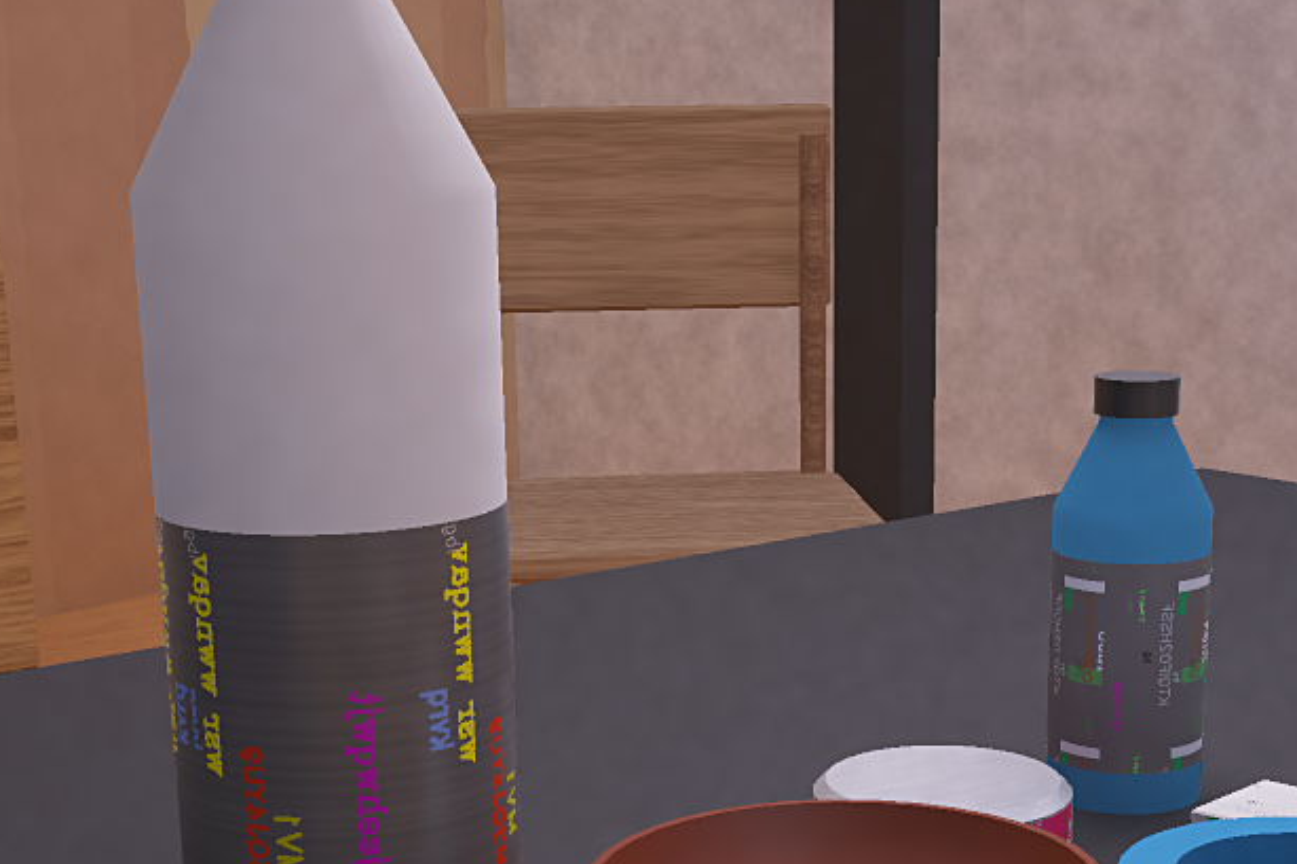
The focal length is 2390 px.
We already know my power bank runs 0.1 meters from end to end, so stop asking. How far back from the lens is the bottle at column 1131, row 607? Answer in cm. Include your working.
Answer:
Actual span ~ 15.6 cm
Edges: (1123, 812), (1137, 371)
Apparent span = sqrt((1137 - 1123)**2 + (812 - 371)**2) = 441 px
Distance = focal length * actual span / apparent span = 2390 * 15.6 / 441 = 84.5 cm
